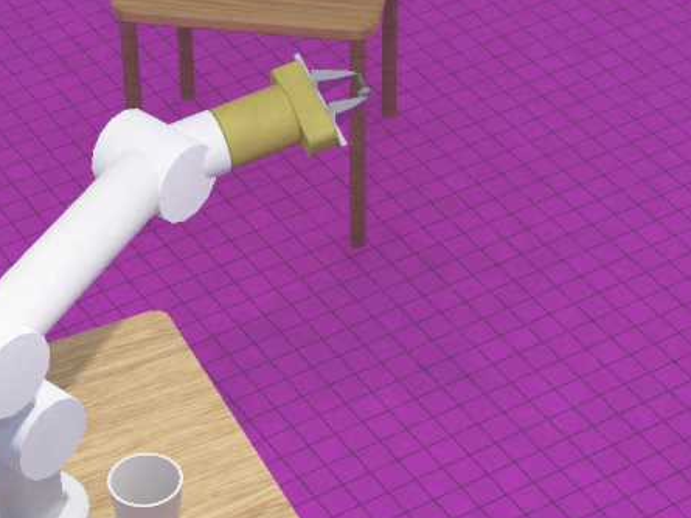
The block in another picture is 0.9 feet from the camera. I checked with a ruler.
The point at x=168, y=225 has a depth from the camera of 13 feet.
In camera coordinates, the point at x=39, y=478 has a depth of 6.8 feet.
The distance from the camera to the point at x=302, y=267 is 12.7 feet.
